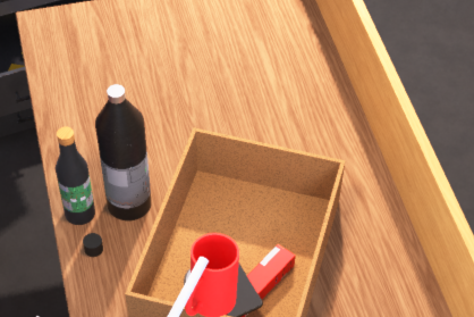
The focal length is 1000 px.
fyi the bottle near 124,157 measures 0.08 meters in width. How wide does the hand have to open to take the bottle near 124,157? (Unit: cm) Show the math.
Real size = 8.0 cm, as given
So the width is 8.0 cm.
